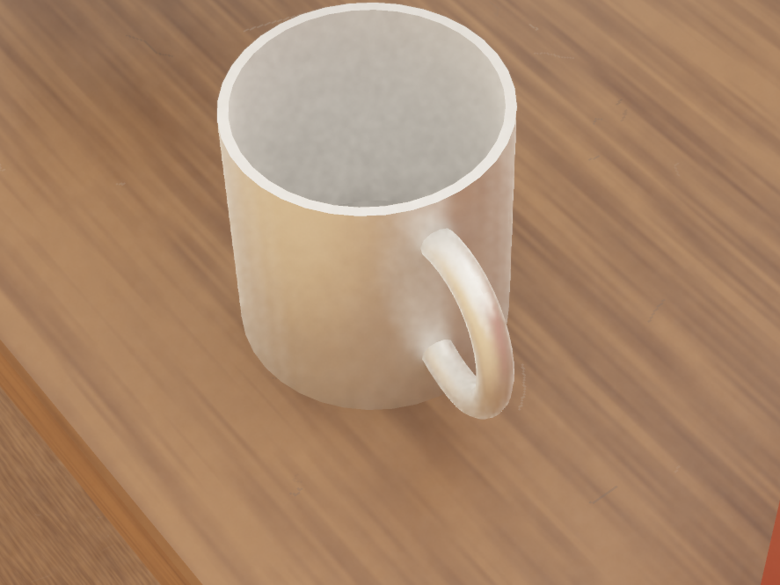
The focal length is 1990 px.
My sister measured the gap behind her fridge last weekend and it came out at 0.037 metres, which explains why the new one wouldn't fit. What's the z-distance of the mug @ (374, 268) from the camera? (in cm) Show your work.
Actual size ≈ 7.8 cm
Endpoints: (228, 209), (512, 211)
Size in pixels = √((512 - 228)² + (211 - 209)²) = 284 px
Distance from the camera = focal length · actual size / size in pixels = 1990 · 7.8 / 284 = 54.7 cm
